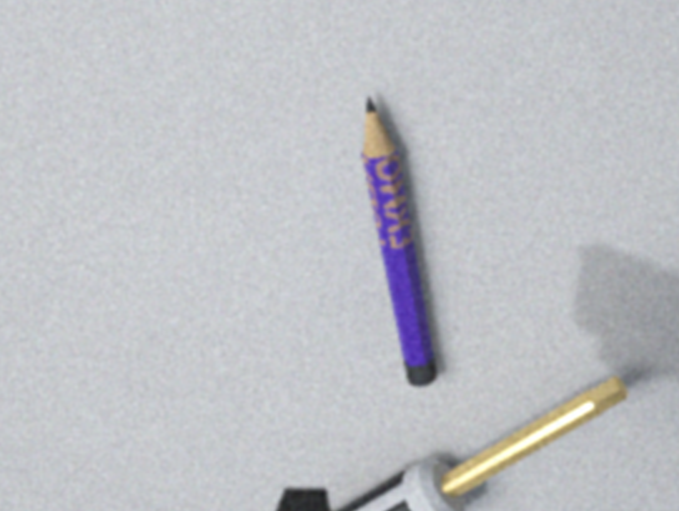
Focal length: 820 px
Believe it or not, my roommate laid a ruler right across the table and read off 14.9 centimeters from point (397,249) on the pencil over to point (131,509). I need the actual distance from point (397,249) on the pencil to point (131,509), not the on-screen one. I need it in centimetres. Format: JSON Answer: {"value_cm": 14.9}
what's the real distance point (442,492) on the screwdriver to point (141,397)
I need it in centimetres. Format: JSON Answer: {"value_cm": 10}
